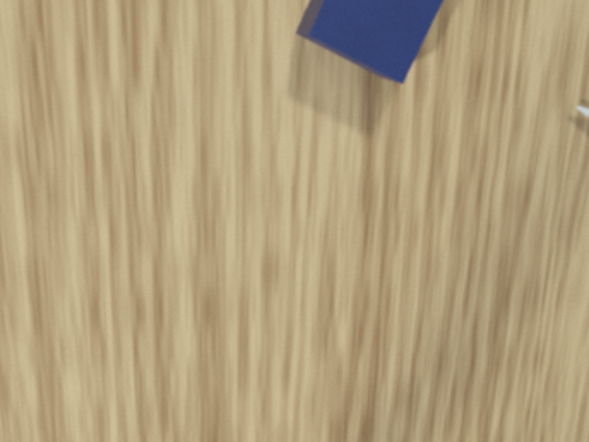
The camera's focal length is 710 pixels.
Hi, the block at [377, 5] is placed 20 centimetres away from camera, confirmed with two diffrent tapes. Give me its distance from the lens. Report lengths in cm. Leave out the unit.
20
